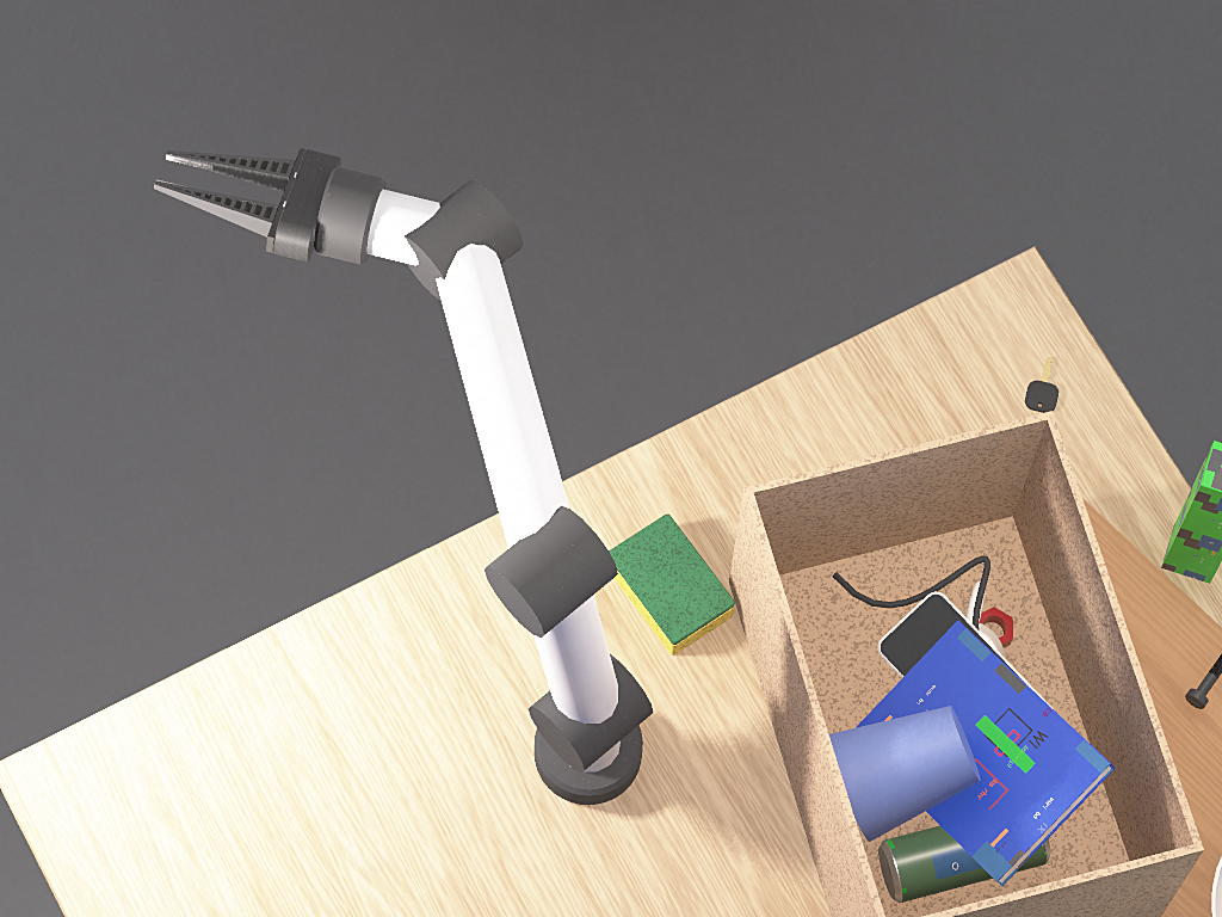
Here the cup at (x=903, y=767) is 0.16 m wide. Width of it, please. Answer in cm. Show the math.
Actual span = 16.0 cm (given)
No estimate is needed, so the answer is 16.0 cm.
